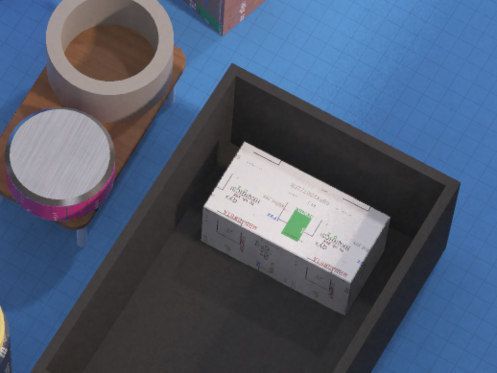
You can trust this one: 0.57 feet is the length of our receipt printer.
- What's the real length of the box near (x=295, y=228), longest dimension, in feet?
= 0.5
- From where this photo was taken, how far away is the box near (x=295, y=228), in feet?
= 8.4
